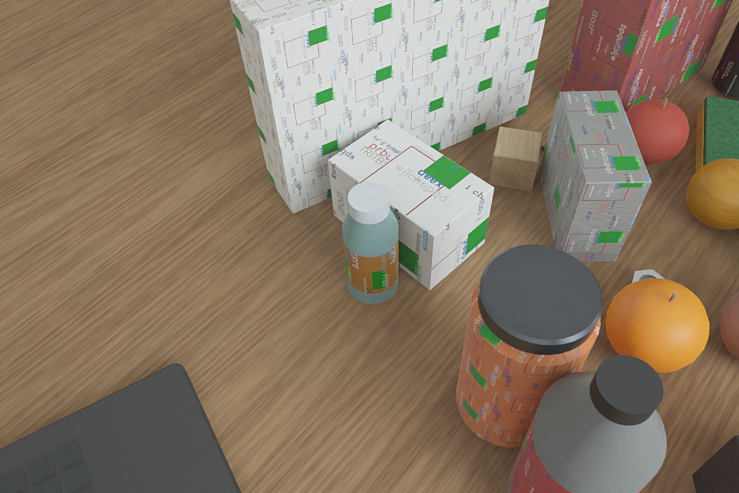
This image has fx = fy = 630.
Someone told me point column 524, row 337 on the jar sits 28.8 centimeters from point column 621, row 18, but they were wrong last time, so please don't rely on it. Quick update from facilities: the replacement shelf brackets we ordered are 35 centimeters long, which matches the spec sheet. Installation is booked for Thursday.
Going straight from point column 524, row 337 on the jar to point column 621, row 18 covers 37.1 centimeters.
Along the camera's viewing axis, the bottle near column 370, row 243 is 46.5 centimeters out.
